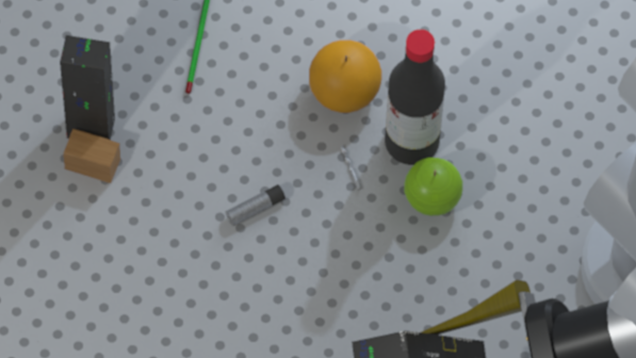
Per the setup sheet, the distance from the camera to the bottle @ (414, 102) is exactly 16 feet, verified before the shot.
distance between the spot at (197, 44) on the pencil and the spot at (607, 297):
2 feet
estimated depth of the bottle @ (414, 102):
16 feet
